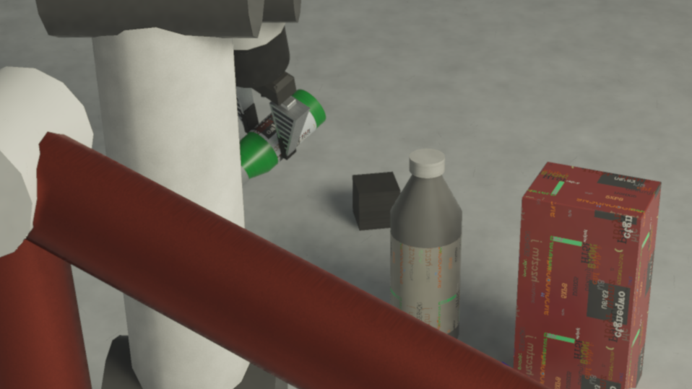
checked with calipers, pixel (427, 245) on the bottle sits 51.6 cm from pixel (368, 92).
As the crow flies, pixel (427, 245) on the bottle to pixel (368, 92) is 51.6 cm.
